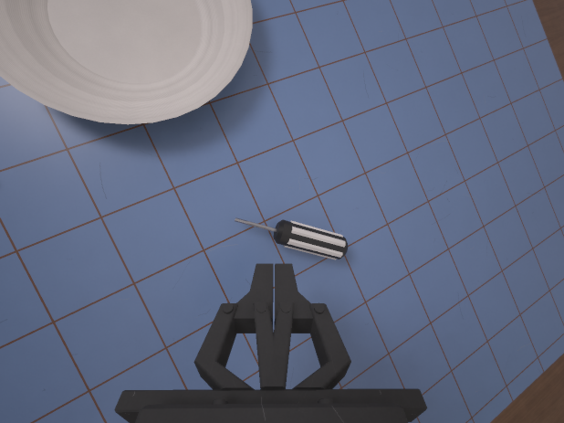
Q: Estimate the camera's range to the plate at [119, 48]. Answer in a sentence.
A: In camera coordinates, the plate at [119, 48] has a depth of 17.8 centimetres.
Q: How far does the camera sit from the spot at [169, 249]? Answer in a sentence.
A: The camera sees the spot at [169, 249] at a depth of 18.4 centimetres.
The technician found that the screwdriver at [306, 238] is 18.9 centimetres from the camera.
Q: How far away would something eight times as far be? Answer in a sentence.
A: That would be 151.2 centimetres.
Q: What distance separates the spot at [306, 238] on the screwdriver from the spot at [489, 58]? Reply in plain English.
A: Straight-line distance, the spot at [306, 238] on the screwdriver to the spot at [489, 58]: 31.5 centimetres.
